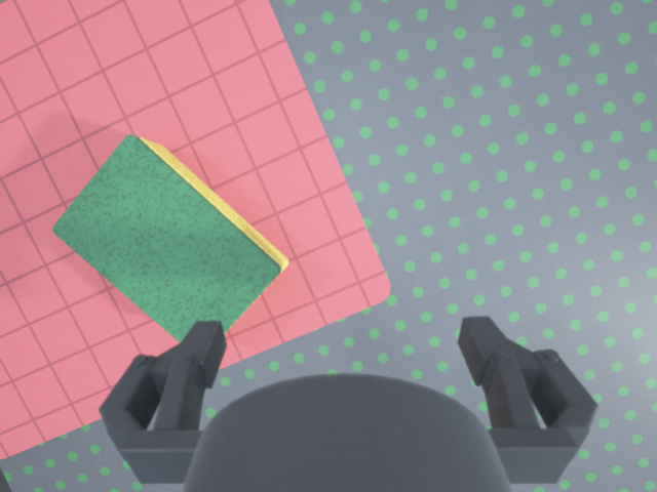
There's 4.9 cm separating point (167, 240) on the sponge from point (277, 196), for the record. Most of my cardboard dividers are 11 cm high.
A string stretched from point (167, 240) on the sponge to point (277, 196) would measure 4.9 cm.
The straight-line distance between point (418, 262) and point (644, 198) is 10.2 cm.
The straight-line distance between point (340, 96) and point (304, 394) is 12.9 cm.
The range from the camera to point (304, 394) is 5.3 cm.
